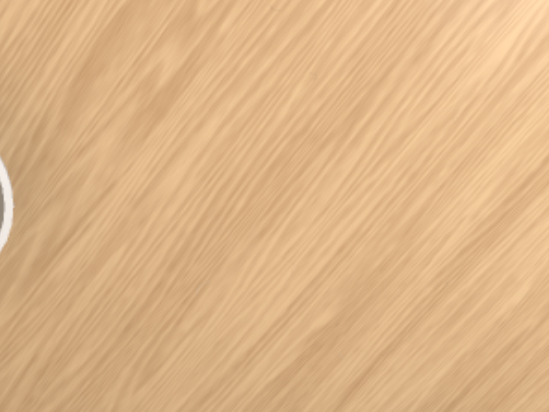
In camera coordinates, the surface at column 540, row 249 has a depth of 24.8 centimeters.
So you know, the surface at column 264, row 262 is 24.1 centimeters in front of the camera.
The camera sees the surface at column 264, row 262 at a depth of 24.1 centimeters.
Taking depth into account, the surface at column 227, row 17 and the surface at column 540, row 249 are 19.4 centimeters apart.
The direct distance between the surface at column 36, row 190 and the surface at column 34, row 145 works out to 1.9 centimeters.
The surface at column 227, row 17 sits 21.2 centimeters from the camera.
